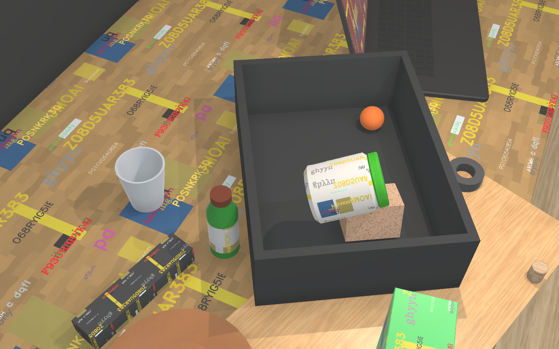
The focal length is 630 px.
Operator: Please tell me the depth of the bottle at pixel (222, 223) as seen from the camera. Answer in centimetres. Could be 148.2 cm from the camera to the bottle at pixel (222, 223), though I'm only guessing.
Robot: Approximately 88.6 cm.
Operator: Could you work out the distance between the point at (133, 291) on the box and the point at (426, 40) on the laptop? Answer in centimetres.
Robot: Approximately 78.5 cm.
